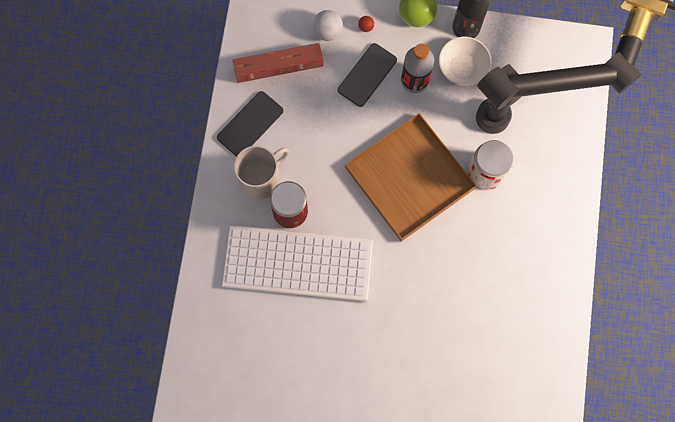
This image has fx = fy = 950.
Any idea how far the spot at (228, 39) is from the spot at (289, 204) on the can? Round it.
0.4m
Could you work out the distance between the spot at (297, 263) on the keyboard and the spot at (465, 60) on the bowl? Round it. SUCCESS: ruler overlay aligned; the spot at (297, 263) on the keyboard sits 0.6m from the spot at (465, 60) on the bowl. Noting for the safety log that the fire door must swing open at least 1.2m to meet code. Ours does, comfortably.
0.6m
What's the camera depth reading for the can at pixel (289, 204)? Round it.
1.9m
